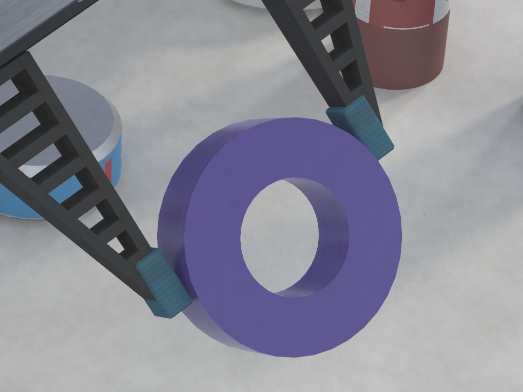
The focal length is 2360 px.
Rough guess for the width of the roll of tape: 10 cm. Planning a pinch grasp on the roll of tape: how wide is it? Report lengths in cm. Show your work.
Distance from the camera: about 63.4 cm
Edges: (157, 225), (401, 246)
Size in the image = sqrt((401 - 157)^2 + (246 - 225)^2) = 245 px
Physical size = distance from the camera * size in the image / focal length = 63.4 * 245 / 2360 = 6.6 cm
